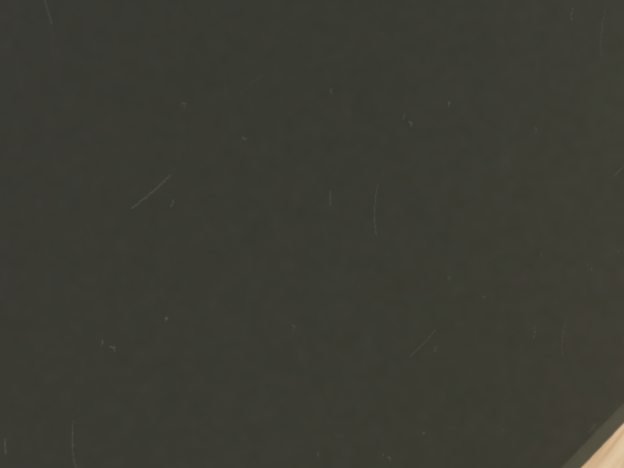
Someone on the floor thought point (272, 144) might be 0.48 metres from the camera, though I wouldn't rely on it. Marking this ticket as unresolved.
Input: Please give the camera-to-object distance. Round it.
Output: 0.39 metres
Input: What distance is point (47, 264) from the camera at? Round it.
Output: 0.35 metres
